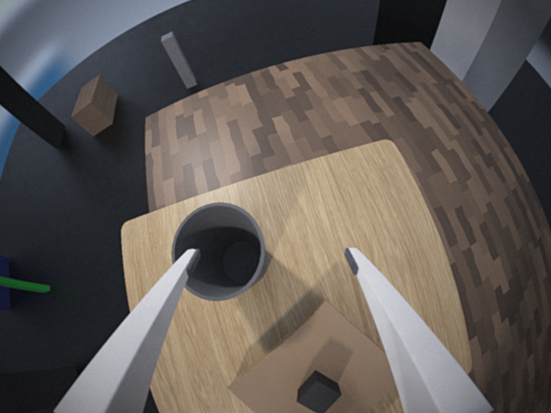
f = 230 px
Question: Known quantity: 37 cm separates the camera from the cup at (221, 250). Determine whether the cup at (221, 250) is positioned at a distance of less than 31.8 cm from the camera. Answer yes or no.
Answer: no

